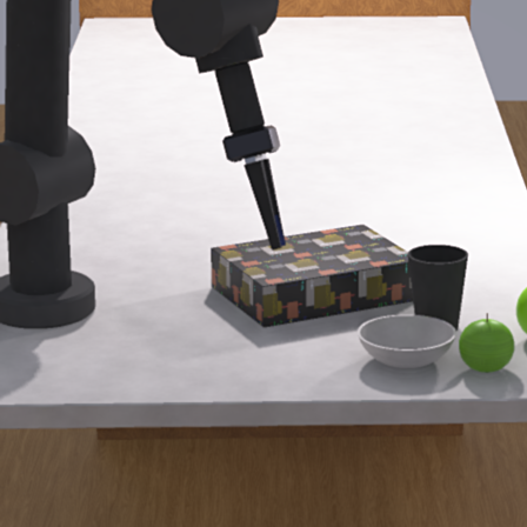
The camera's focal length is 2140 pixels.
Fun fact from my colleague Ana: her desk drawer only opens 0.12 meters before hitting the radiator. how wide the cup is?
About 0.06 meters.
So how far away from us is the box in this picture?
About 2.63 meters.
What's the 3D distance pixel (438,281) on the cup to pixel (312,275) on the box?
About 0.17 meters.
